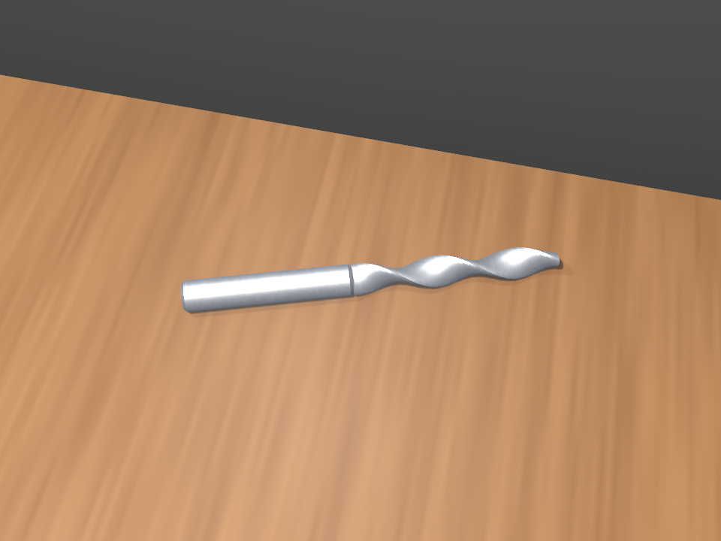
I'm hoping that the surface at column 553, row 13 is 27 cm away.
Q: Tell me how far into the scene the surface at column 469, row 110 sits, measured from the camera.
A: 23.4 cm
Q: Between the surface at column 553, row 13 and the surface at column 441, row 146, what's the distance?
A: 4.8 cm
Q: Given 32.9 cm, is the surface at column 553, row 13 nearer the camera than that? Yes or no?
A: Yes
